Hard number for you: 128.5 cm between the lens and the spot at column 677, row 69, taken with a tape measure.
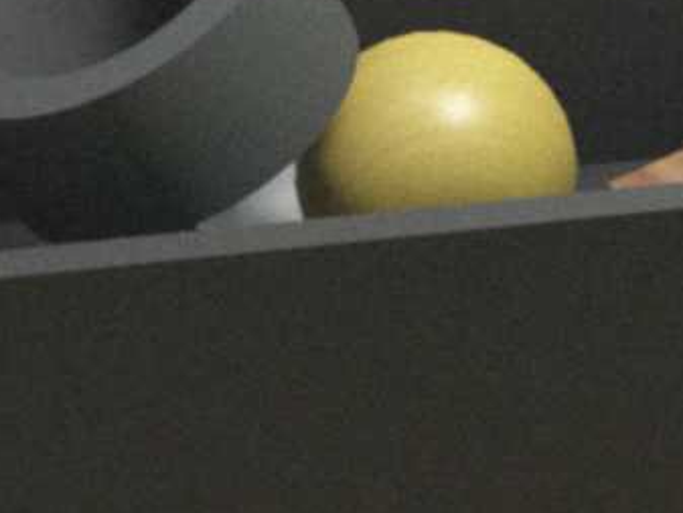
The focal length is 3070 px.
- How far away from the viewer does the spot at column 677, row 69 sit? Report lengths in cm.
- 128.5 cm.
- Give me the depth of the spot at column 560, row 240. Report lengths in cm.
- About 102.3 cm.
